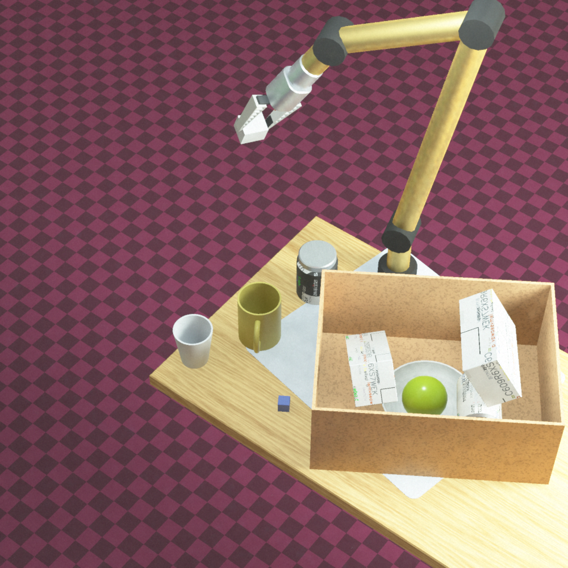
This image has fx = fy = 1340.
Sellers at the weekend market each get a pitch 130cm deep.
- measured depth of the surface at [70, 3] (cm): 433
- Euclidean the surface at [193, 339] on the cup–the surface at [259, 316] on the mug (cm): 14
